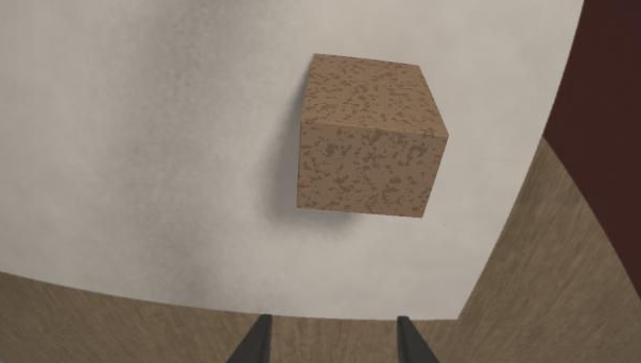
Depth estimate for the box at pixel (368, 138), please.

18.5 centimetres

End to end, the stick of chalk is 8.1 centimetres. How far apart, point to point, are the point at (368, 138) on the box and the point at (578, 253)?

195.3 centimetres

